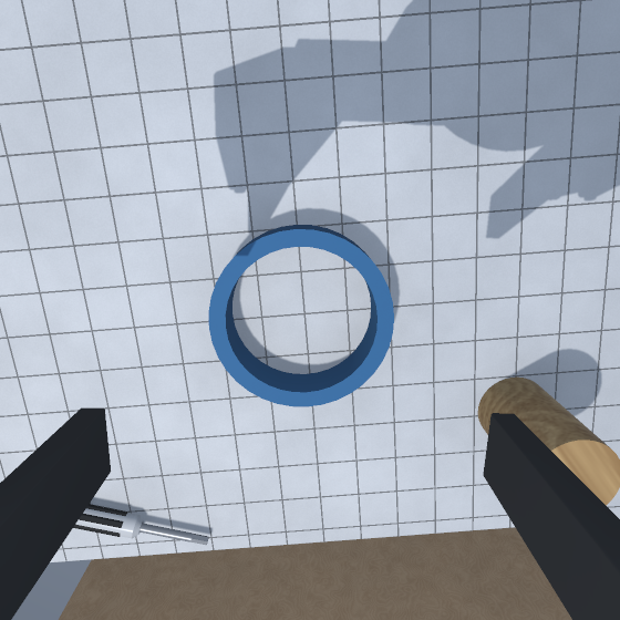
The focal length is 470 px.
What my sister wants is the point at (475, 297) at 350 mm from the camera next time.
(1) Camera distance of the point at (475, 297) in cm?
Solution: Around 25.9cm.
